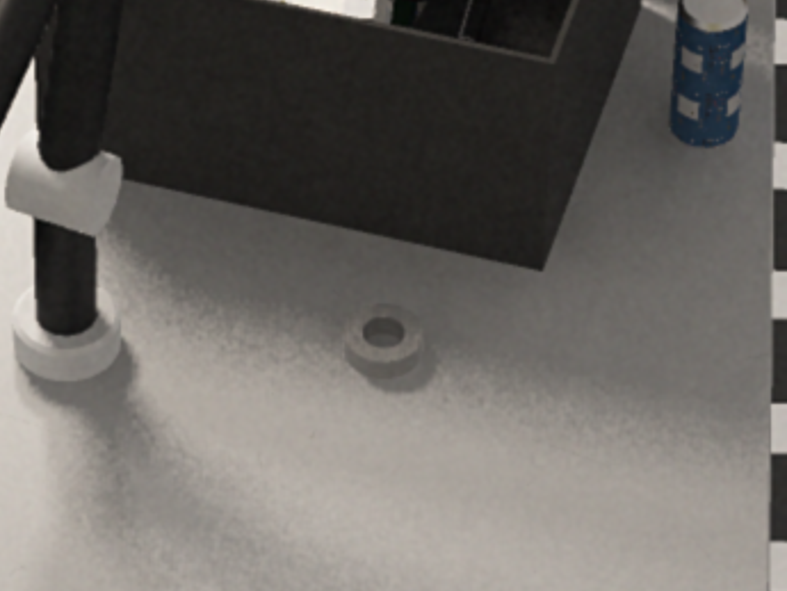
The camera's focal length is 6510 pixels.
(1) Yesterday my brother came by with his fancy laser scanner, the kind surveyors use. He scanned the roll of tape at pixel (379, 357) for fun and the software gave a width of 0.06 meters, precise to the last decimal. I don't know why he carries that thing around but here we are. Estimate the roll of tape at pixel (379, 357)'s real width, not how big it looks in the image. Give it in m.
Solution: 0.06
